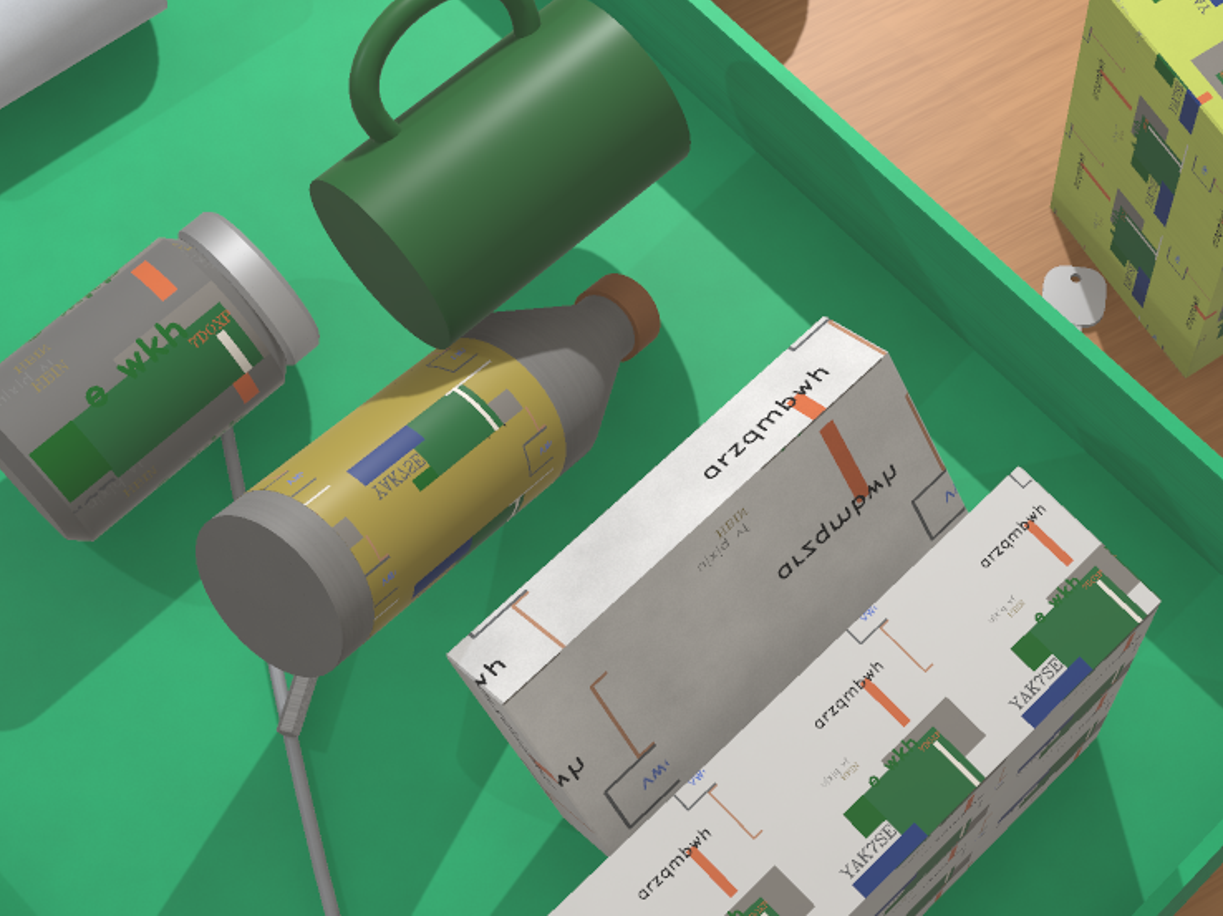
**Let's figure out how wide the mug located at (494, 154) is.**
0.124 metres

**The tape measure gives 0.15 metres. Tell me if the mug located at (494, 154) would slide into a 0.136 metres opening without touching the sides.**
nope

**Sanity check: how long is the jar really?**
0.135 metres

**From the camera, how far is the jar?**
1.104 metres

